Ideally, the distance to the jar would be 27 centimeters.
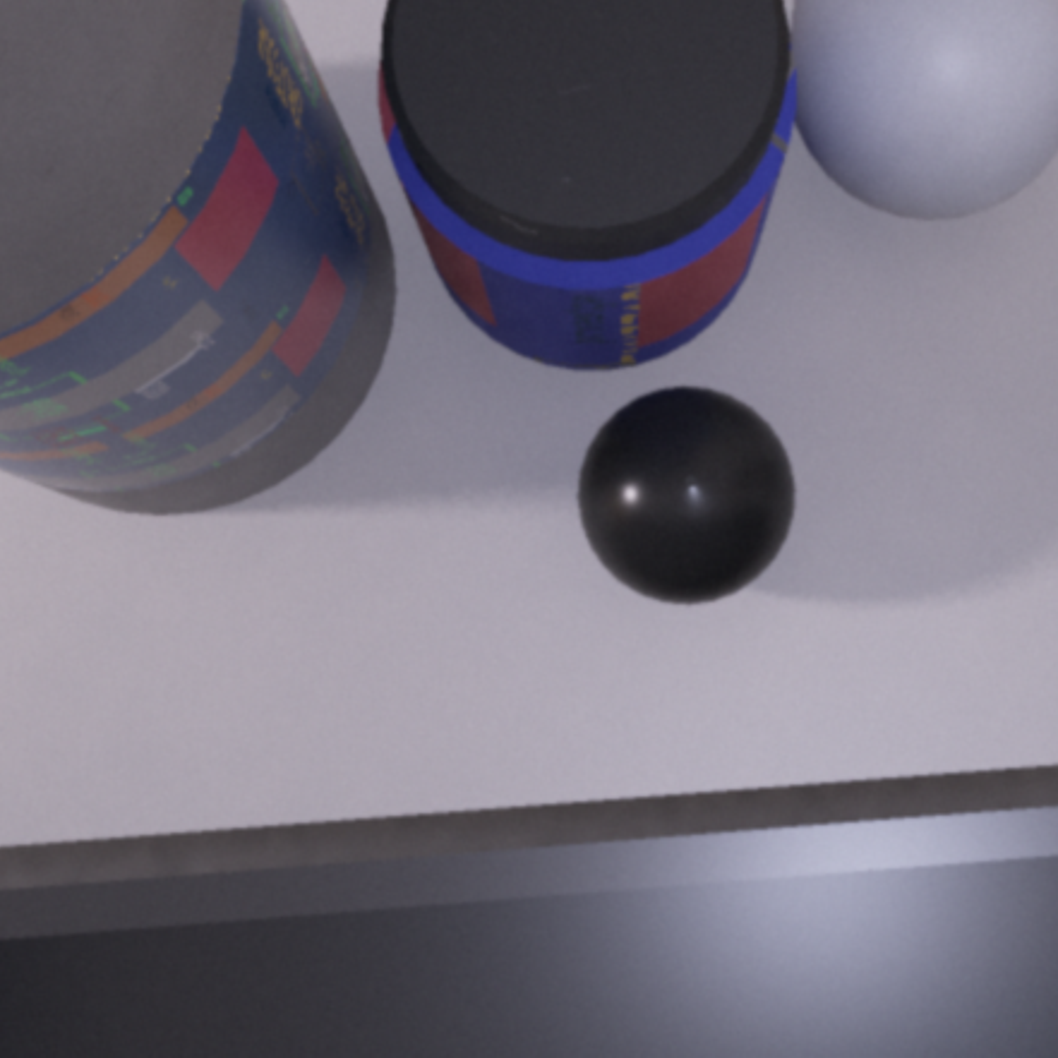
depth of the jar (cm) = 27.7
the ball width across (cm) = 3.8
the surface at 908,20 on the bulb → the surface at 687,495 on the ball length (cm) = 9.1
